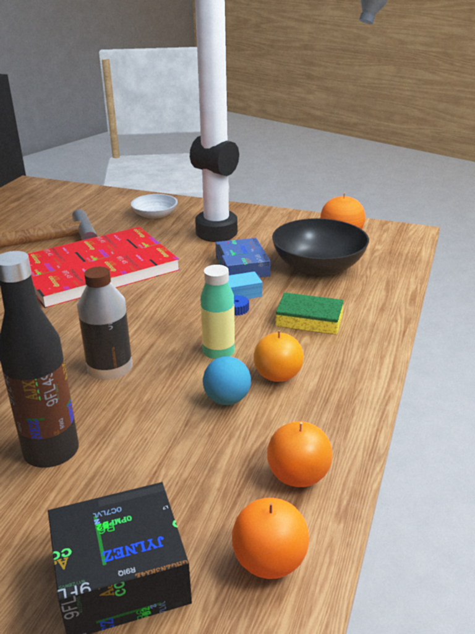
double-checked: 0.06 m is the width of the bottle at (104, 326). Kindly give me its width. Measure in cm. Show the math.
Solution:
True size = 6.0 cm (given)
There's nothing to calculate: the width is 6.0 cm.
